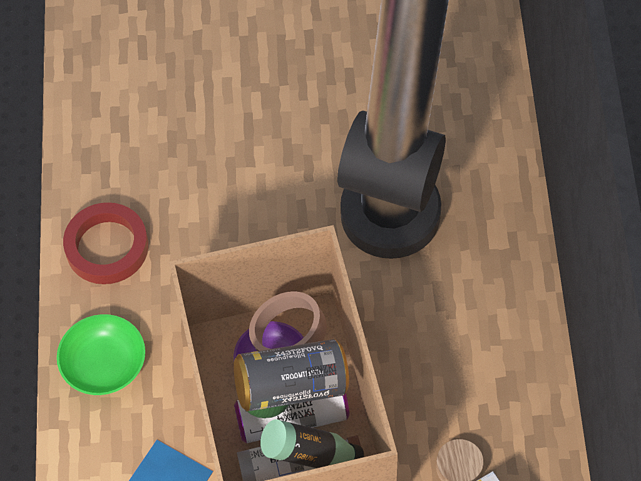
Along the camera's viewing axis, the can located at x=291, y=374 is 1.9 m out.
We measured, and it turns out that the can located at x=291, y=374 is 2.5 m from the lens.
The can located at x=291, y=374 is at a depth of 2.5 m.
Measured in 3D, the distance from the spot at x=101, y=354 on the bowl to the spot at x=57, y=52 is 0.6 m.
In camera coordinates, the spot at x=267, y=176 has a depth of 2.9 m.
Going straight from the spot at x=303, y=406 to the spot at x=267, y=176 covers 0.5 m.
